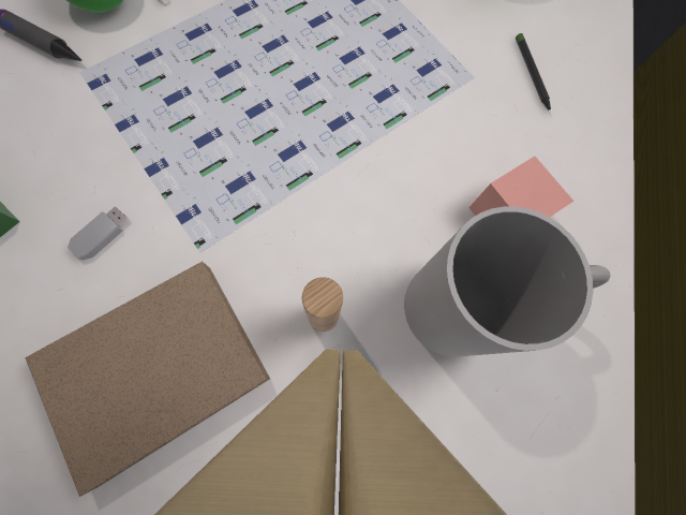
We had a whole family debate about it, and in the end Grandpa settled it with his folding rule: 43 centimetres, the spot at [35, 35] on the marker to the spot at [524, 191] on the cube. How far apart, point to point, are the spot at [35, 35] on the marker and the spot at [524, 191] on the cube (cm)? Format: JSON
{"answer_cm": 43}
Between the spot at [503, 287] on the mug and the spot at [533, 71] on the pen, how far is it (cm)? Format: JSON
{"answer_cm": 22}
